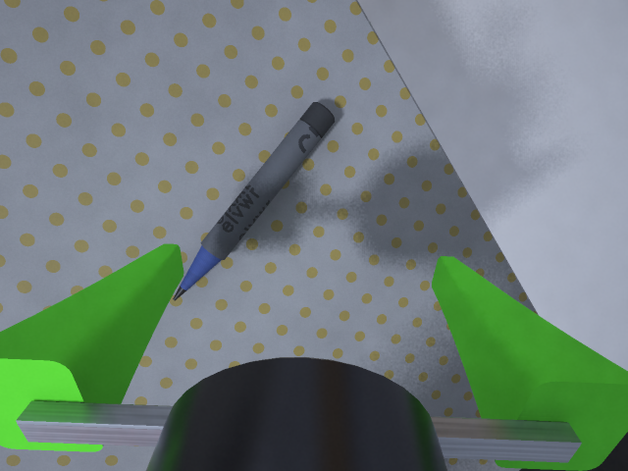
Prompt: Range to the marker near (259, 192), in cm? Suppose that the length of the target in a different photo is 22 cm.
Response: 18 cm.

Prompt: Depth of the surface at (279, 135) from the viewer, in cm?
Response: The surface at (279, 135) sits about 19.3 cm away.

